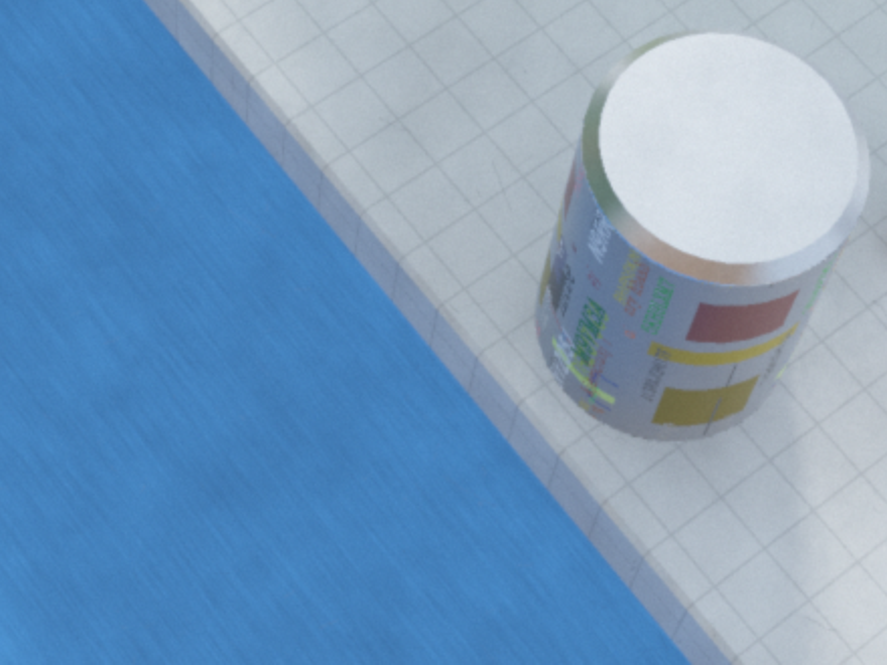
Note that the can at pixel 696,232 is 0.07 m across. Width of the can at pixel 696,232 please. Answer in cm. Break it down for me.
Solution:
Actual size = 7.0 cm (as stated)
So the width is 7.0 cm.
